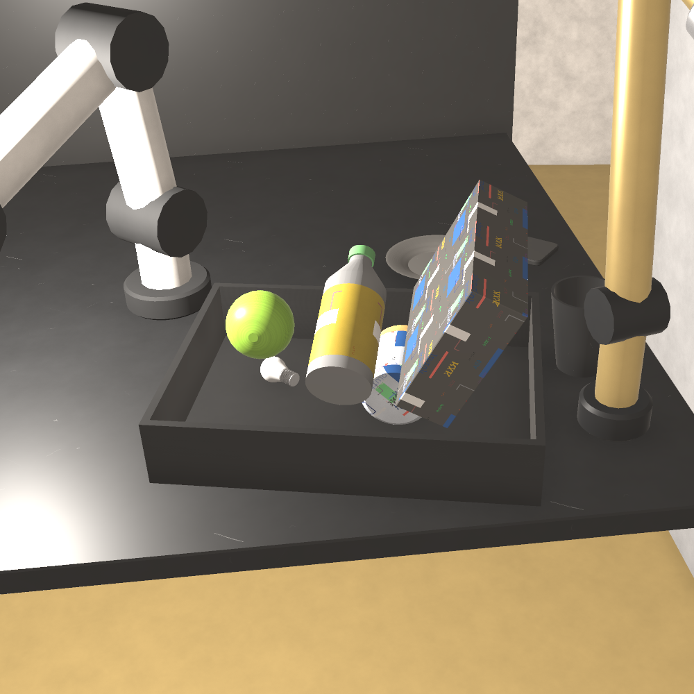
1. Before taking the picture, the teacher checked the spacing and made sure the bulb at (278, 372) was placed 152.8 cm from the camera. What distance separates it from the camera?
152.8 cm
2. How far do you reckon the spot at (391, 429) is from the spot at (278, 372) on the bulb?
20.8 cm
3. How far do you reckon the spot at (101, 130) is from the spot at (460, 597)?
143.1 cm
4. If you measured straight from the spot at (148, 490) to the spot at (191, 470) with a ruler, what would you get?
6.6 cm
